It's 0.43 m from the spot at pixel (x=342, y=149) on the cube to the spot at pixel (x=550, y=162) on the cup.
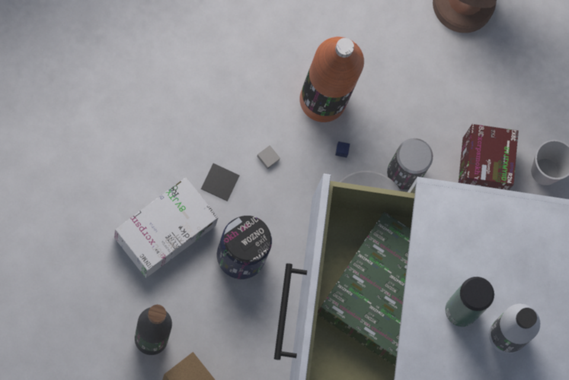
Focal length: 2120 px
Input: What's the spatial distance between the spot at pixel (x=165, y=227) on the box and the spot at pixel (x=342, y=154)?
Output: Around 0.4 m.
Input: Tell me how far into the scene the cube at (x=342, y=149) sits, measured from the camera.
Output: Around 4.25 m.
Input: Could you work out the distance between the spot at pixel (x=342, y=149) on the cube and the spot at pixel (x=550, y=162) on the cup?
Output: 0.43 m.
